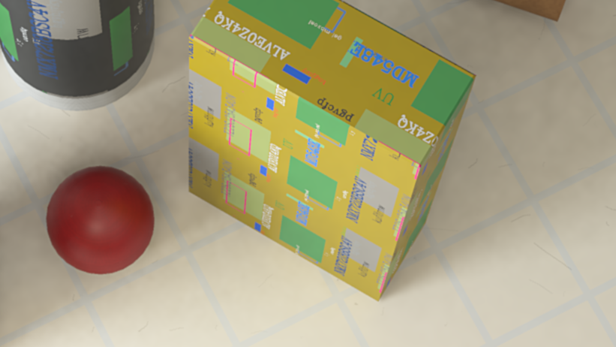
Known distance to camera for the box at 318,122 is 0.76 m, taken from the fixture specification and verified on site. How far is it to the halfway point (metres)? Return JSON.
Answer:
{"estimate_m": 0.38}
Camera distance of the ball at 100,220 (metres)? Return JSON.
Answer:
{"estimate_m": 0.87}
